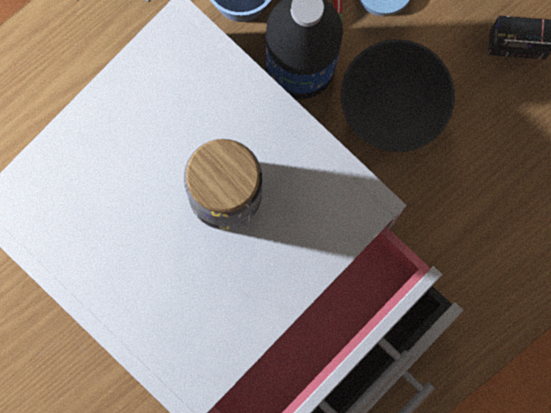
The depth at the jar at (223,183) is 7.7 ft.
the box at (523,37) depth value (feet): 9
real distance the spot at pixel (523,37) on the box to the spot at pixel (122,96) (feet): 1.9
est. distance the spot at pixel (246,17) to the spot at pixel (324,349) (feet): 1.6
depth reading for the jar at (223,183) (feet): 7.7
